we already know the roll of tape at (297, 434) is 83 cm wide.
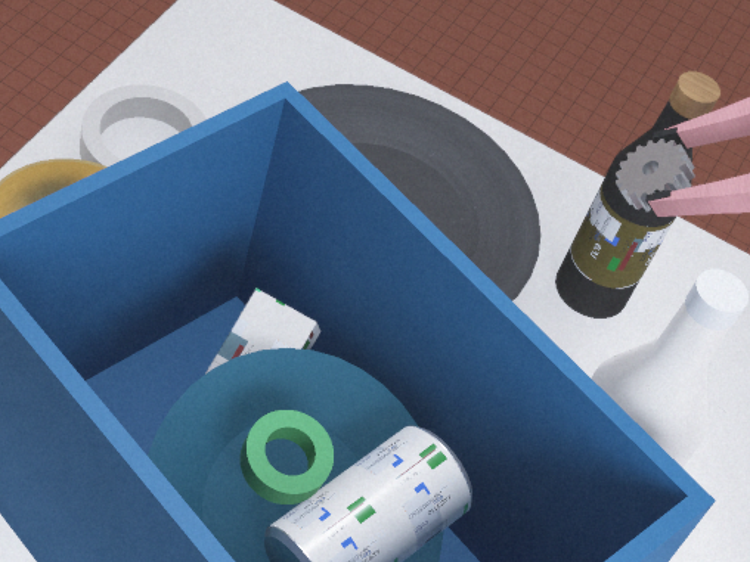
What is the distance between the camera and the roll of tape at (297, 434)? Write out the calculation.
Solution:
83 cm can't be right, so I'll go by the picture.
Actual size: about 5.4 cm
Edges: (250, 433), (324, 482)
Size in pixels = sqrt((324 - 250)^2 + (482 - 433)^2) = 89 px
Focal length: about 1550 px
Distance from the camera = focal length * actual size / size in pixels = 1550 * 5.4 / 89 = 94.0 cm
